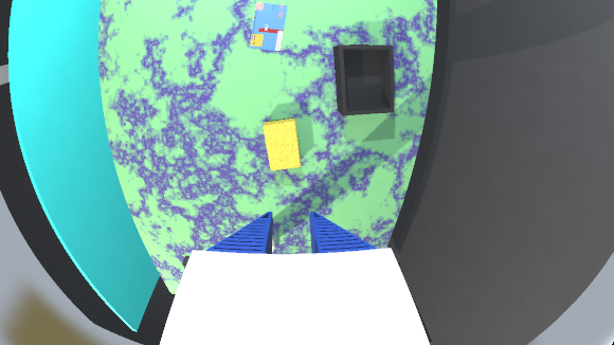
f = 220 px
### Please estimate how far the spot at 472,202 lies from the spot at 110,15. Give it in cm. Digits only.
98.9

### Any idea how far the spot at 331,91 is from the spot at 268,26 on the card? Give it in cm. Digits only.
16.3

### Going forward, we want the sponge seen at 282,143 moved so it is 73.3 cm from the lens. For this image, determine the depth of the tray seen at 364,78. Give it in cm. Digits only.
37.5

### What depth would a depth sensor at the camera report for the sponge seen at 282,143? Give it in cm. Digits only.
38.8

